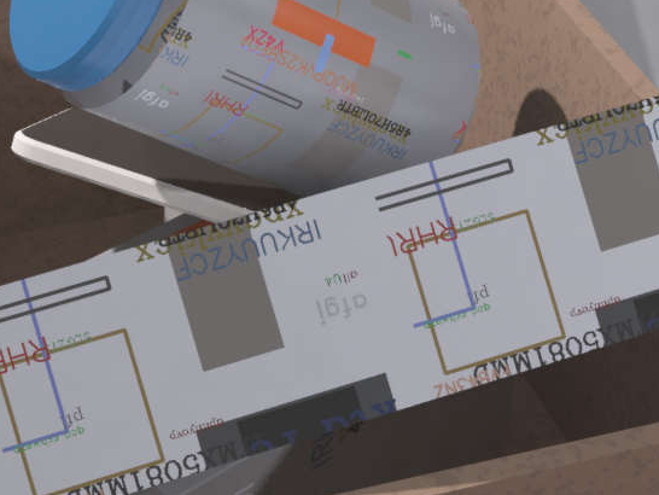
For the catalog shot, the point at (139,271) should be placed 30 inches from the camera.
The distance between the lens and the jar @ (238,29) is 27 inches.
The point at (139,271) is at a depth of 21 inches.
